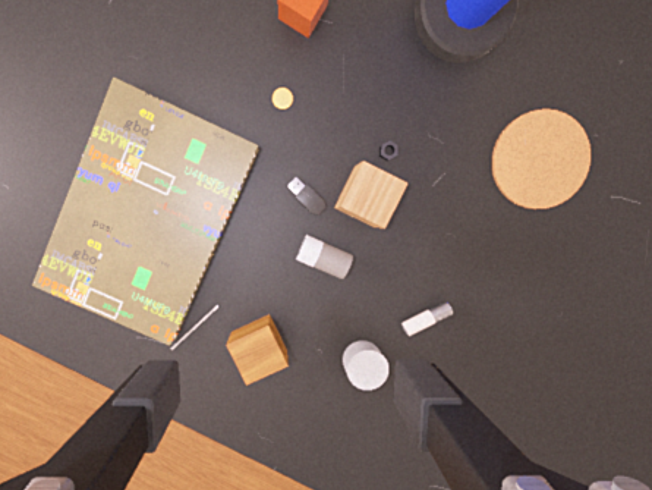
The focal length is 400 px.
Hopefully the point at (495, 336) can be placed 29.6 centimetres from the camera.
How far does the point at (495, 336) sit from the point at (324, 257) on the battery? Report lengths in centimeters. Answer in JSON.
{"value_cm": 20.6}
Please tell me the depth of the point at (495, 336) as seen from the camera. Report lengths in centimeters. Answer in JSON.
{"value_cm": 44.3}
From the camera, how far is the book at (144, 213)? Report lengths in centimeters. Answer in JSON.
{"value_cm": 37.3}
